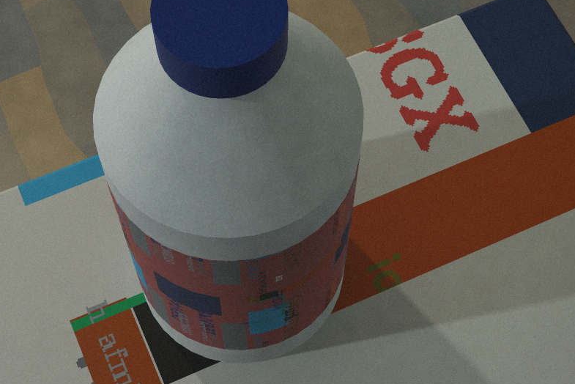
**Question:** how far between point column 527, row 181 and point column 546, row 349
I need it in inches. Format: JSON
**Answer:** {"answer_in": 2.4}

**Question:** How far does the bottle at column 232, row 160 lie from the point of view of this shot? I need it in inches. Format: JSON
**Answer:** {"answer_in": 10.3}

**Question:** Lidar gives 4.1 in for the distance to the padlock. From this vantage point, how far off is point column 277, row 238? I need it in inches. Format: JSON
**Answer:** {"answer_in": 11}

